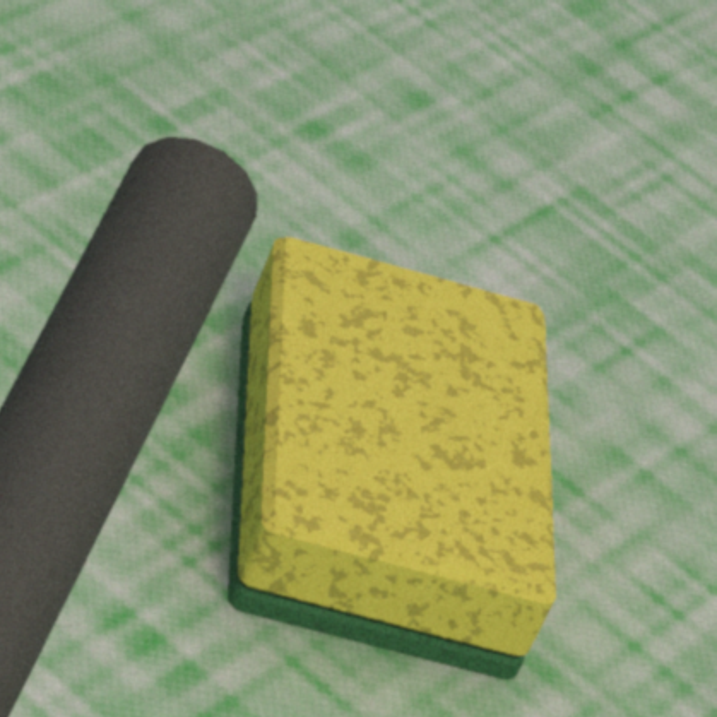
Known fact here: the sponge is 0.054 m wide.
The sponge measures 0.054 m across.
